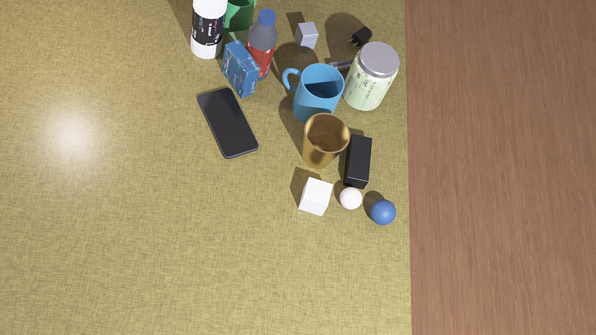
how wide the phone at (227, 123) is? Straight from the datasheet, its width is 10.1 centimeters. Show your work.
Real size ≈ 10.1 cm (from the question)
Answer: 10.1 cm
